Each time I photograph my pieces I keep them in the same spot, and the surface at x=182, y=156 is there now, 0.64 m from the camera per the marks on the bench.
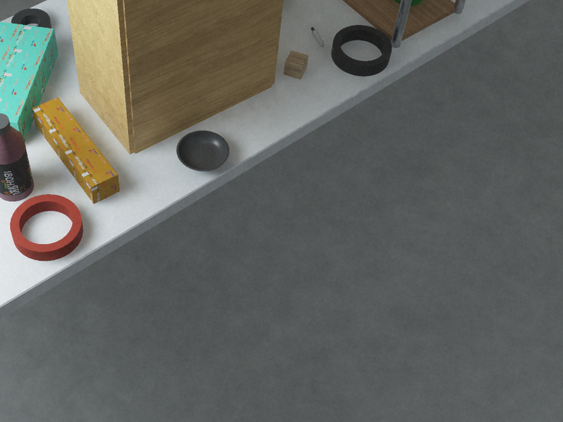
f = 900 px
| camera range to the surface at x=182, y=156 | 0.64 m |
